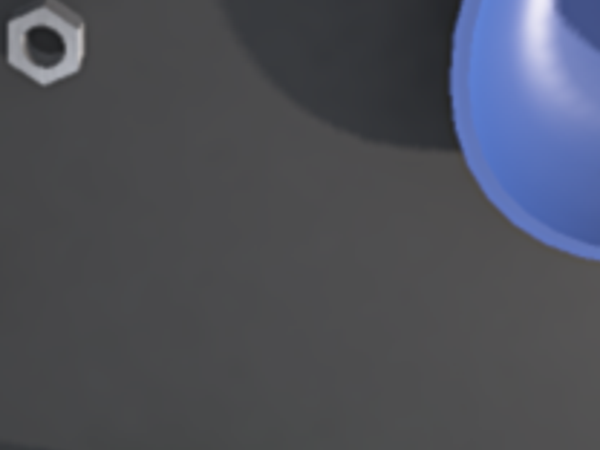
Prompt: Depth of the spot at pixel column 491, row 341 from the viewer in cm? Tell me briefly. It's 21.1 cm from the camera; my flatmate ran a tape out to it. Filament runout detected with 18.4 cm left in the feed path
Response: The z-distance from the camera to the spot at pixel column 491, row 341 is 21.1 cm.

